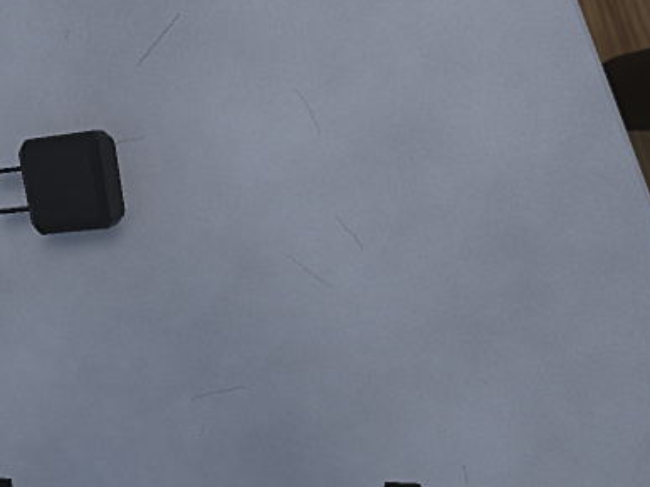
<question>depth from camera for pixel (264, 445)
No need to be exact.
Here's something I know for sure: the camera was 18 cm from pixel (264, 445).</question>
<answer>18 cm</answer>
